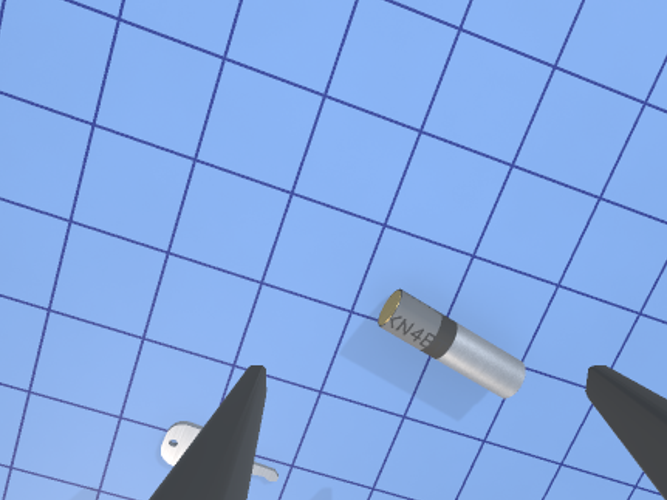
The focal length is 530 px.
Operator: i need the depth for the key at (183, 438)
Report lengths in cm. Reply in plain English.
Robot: 24.3 cm, roughly.
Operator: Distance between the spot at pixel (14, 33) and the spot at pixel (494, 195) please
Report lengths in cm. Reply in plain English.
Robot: About 19.8 cm.
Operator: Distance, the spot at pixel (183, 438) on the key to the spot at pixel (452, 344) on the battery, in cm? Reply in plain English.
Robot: Roughly 12.9 cm in a straight line.
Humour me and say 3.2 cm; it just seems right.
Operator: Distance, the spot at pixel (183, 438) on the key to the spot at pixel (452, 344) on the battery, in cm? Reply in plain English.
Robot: It comes to 12.9 cm.
